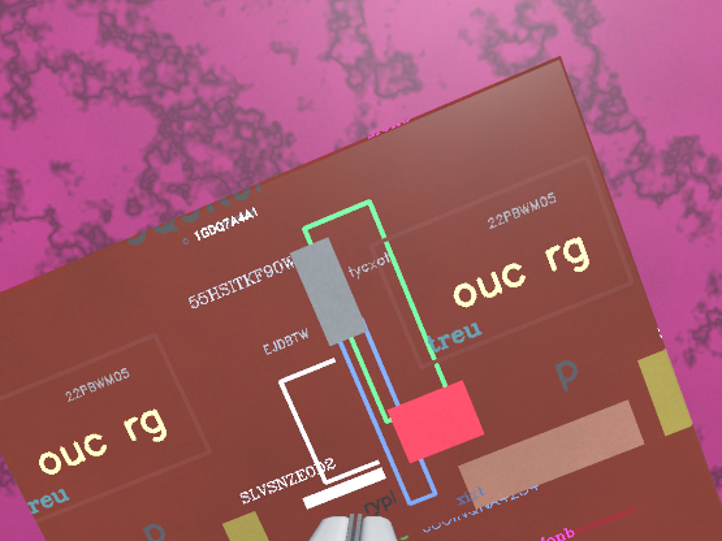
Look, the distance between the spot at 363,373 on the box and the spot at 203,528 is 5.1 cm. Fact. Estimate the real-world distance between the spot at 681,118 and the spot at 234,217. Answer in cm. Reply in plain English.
It comes to 11 cm.
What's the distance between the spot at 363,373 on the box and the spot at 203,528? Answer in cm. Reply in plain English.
I get 5.1 cm.
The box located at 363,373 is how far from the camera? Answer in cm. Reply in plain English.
The camera is 12 cm from the box located at 363,373.
